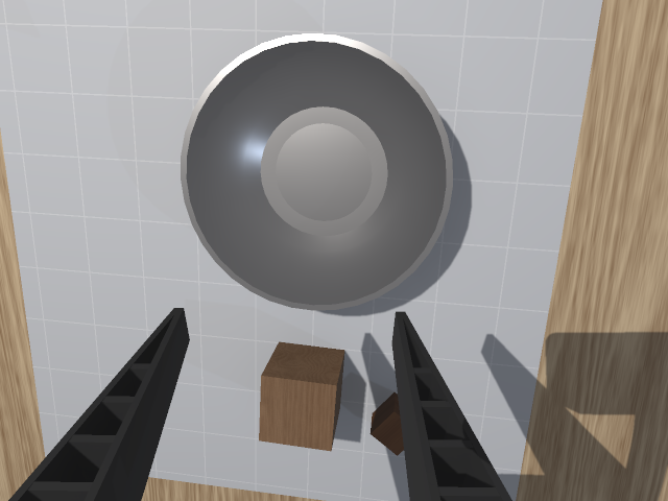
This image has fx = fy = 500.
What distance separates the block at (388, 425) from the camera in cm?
Around 28.4 cm.
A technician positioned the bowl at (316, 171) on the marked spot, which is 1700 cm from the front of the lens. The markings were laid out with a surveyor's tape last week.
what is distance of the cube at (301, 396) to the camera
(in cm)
Its depth is about 26.3 cm.
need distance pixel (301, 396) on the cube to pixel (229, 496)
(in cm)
Approximately 13 cm.
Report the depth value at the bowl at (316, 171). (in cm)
That 1700 cm doesn't fit this picture. I'd estimate 26.7 cm.
